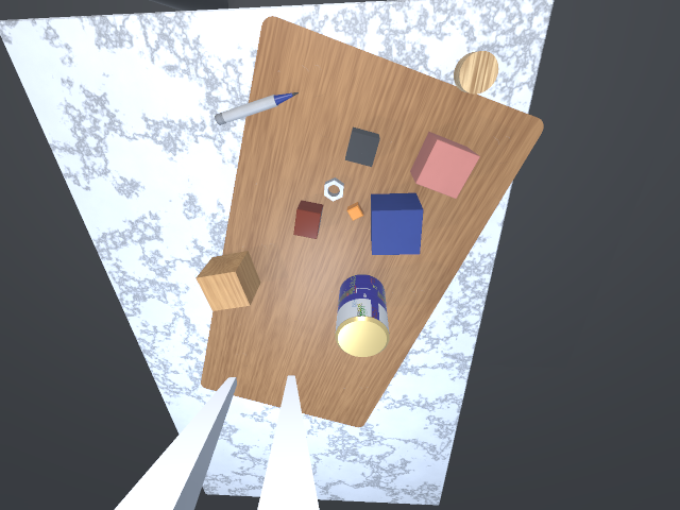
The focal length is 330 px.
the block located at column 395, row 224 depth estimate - 41 centimetres
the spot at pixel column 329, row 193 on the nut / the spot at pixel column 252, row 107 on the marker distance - 14 centimetres
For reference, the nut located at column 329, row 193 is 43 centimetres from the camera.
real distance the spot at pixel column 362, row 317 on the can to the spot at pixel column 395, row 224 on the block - 12 centimetres
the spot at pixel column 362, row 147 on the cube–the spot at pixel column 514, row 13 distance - 20 centimetres
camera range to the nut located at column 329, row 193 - 43 centimetres
